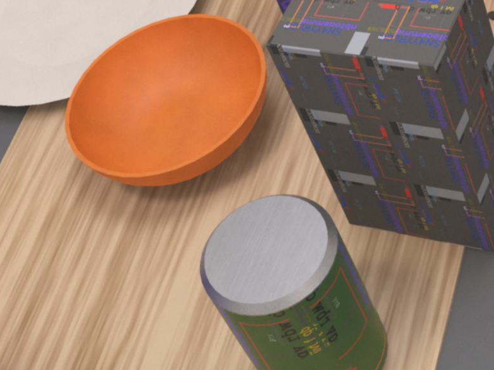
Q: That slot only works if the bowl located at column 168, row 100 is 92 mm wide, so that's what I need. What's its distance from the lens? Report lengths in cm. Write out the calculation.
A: True size ~ 13.9 cm
Edge pixels: (69, 145), (264, 60)
Apparent size = sqrt((264 - 69)**2 + (145 - 60)**2) = 213 px
Focal length ~ 1300 px
Depth = focal length * true size / apparent size = 1300 * 13.9 / 213 = 84.8 cm
